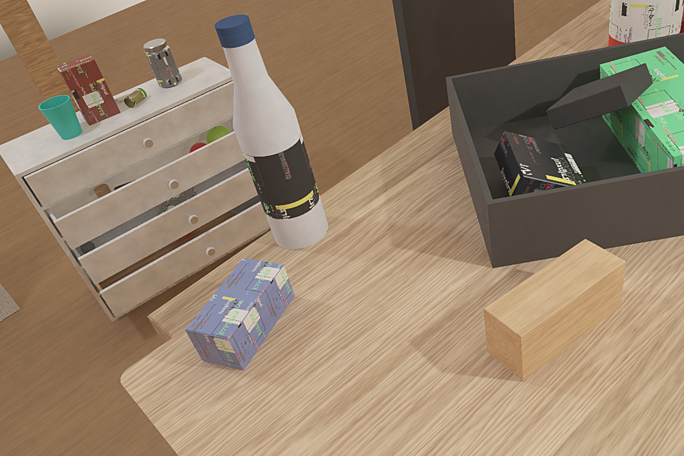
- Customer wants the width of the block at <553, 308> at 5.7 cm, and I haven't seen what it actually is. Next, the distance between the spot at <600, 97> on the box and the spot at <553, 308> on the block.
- 26.5 cm
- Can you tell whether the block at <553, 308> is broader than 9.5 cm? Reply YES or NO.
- NO
